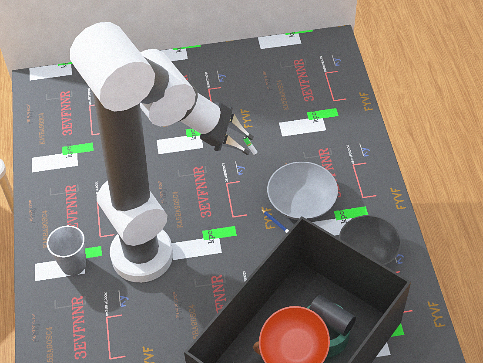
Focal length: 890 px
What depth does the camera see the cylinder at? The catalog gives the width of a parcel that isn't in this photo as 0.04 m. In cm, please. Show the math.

Real size ≈ 4.4 cm
Endpoints: (326, 324), (337, 305)
Apparent size = sqrt((337 - 326)^2 + (324 - 305)^2) = 22 px
Distance = focal length * real size / apparent size = 890 * 4.4 / 22 = 178.0 cm
